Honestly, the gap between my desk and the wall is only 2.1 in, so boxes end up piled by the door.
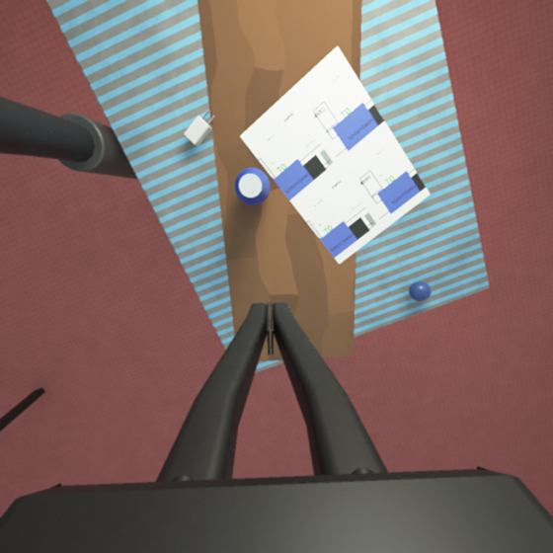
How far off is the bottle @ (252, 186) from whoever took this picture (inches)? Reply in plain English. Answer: Seen from the camera, the bottle @ (252, 186) lies at a depth of 14.5 in.
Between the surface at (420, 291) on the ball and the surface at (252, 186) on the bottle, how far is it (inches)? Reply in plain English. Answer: Measured in 3D, the distance from the surface at (252, 186) on the bottle to the surface at (420, 291) on the ball is 15 in.
